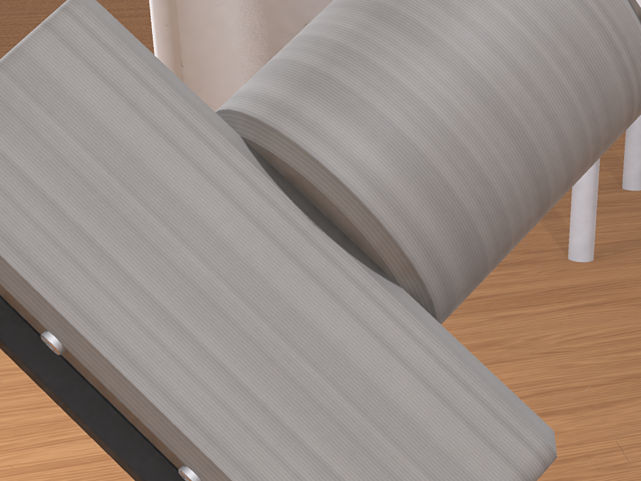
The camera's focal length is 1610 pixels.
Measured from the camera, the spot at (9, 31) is 354 cm away.
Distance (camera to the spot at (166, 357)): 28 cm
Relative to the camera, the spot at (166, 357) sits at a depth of 28 cm.
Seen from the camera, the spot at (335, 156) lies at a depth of 28 cm.
